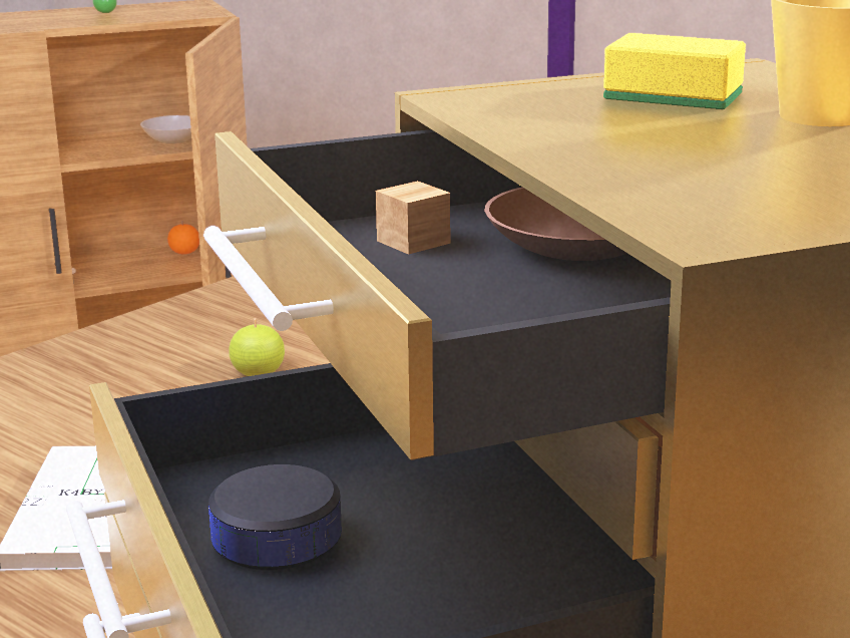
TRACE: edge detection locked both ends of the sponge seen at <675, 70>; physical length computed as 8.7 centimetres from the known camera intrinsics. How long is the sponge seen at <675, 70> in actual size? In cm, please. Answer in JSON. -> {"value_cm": 8.7}
